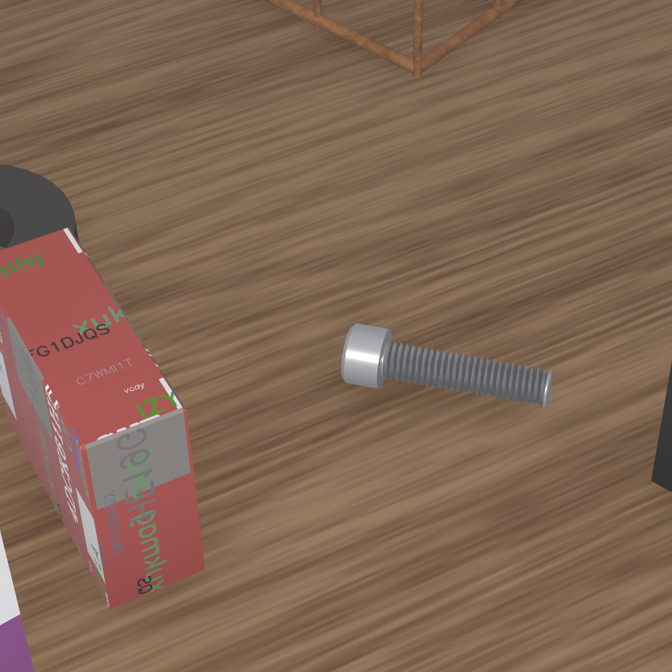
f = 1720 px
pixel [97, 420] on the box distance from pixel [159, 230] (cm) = 16.3
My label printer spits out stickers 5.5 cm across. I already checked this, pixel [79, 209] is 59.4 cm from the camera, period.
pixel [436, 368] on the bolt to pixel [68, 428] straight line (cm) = 13.2
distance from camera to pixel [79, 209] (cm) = 59.4
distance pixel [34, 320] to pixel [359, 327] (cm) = 10.9
